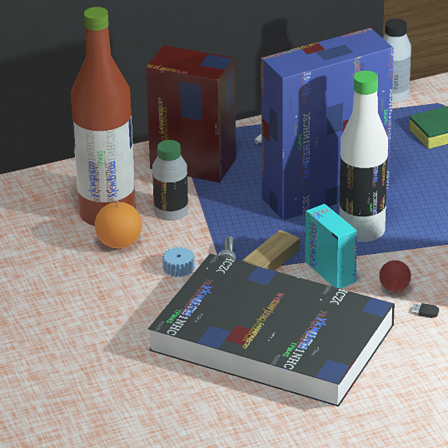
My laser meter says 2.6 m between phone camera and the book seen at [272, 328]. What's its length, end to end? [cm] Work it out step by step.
Depth ≈ 260.0 cm (given)
Edge pixels: (173, 298), (372, 356)
Size in pixels = √((372 − 173)² + (356 − 298)²) = 207 px
Focal length ≈ 2100 px
Real size = depth × size in pixels / focal length = 260.0 × 207 / 2100 = 25.6 cm
